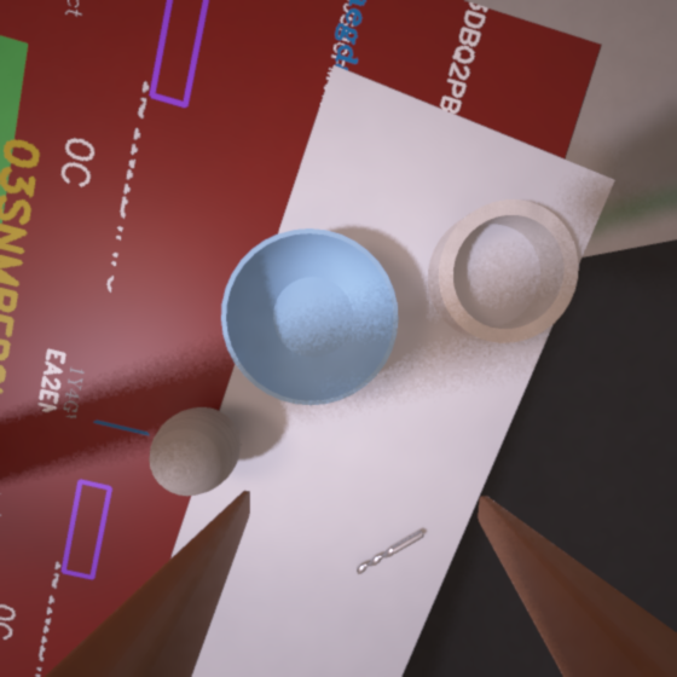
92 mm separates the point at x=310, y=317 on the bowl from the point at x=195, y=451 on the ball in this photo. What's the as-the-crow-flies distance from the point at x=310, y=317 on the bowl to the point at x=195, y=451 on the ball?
92 mm
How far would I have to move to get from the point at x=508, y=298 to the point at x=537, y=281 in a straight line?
around 20 mm
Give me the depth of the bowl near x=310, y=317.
around 184 mm
